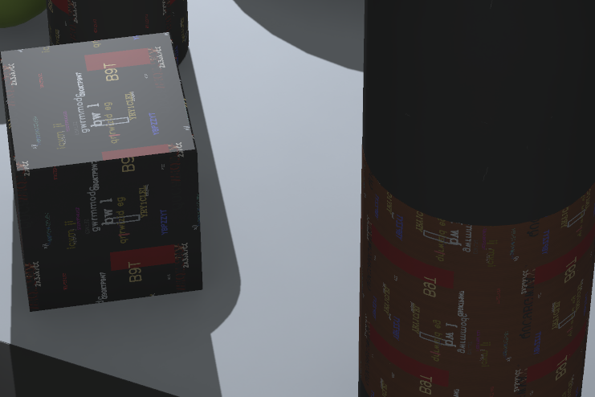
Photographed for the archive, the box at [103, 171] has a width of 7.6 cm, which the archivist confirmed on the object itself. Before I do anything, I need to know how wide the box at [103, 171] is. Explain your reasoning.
True size = 7.6 cm (given)
There's nothing to calculate: the width is 7.6 cm.
